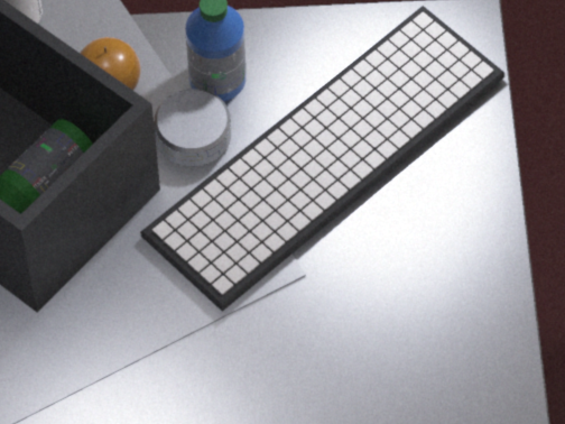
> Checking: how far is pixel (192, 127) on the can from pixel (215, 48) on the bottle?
about 0.09 m
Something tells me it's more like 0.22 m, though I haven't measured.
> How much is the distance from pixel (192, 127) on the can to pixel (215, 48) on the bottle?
about 0.09 m
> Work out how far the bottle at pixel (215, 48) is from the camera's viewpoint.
about 2.79 m
